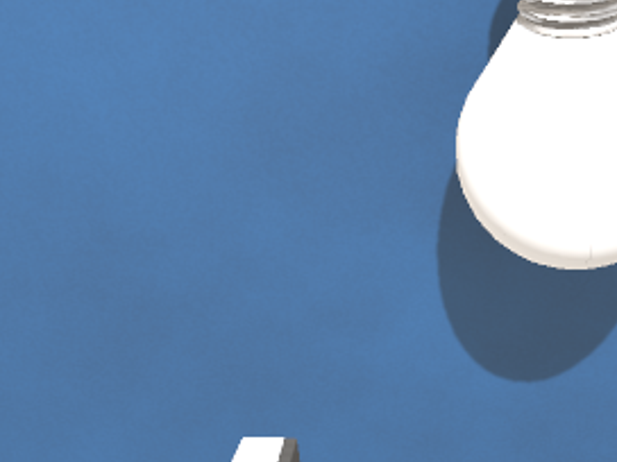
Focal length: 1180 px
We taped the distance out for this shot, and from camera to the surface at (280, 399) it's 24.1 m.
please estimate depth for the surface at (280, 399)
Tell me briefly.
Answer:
It looks closer to 24.1 cm, so I'd double-check that 24.1 m.
